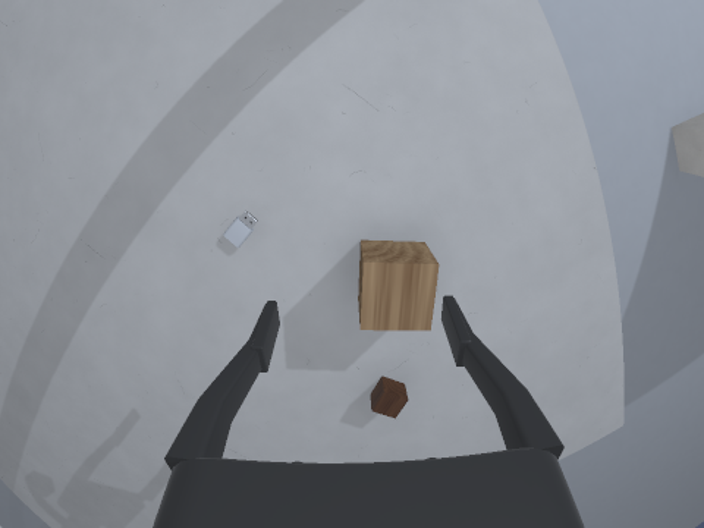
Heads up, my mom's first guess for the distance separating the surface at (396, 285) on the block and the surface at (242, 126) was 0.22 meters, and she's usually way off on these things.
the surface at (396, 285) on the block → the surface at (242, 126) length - 0.179 meters
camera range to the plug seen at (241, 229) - 0.318 meters
